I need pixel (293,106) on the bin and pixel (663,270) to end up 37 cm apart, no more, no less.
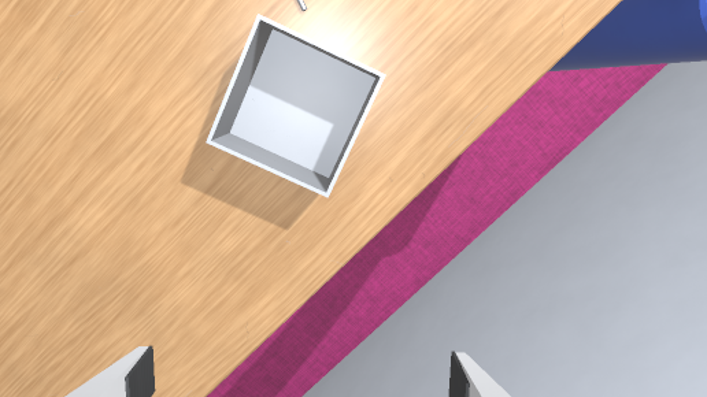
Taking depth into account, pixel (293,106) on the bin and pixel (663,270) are 49 cm apart.
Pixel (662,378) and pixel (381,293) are 63 cm apart.
